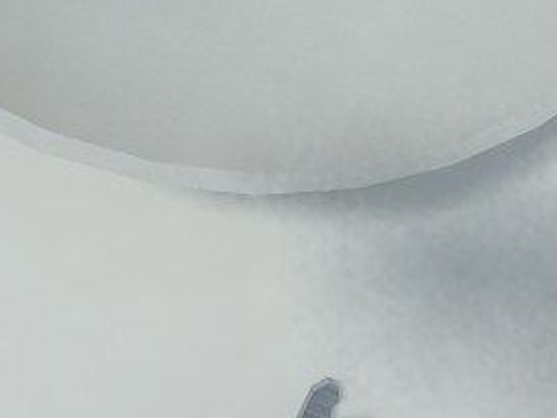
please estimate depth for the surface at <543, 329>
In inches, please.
approximately 6 inches

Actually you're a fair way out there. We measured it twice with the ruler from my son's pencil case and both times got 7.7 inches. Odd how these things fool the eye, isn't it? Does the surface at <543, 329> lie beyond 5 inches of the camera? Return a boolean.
true

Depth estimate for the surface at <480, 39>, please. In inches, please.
approximately 5.8 inches

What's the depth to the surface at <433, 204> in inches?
approximately 7.3 inches

